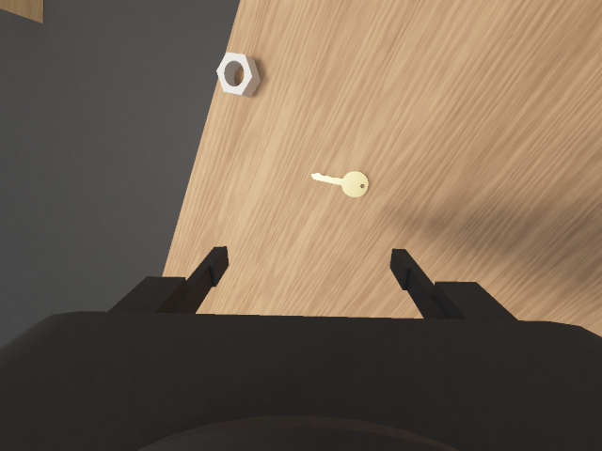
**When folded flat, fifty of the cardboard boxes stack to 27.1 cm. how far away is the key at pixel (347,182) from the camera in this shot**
The distance from the camera to the key at pixel (347,182) is 24.3 cm.

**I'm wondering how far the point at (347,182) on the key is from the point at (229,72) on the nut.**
In the real scene, the point at (229,72) on the nut and the point at (347,182) on the key are separated by 15.1 cm, point to point.

